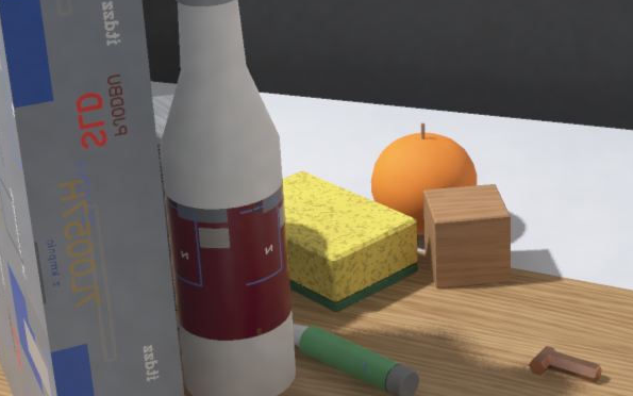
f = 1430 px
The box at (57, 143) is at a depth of 57 cm.
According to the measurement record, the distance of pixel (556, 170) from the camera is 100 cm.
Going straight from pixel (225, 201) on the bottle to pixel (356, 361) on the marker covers 12 cm.
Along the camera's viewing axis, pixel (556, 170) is 100 cm out.
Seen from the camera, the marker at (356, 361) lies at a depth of 76 cm.
